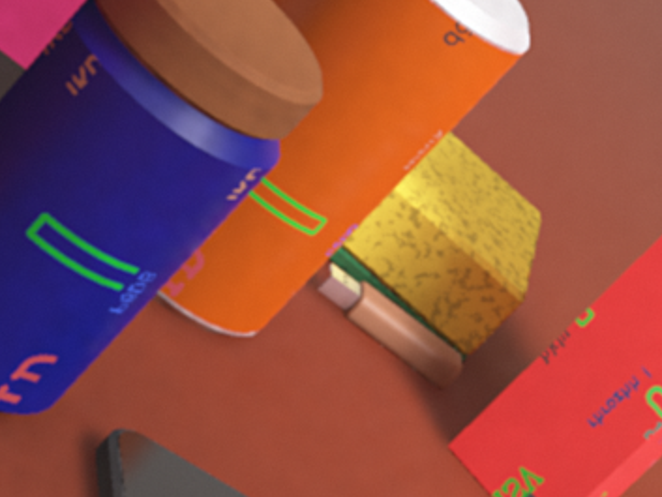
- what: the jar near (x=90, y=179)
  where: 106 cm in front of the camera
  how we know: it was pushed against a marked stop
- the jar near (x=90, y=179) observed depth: 106 cm
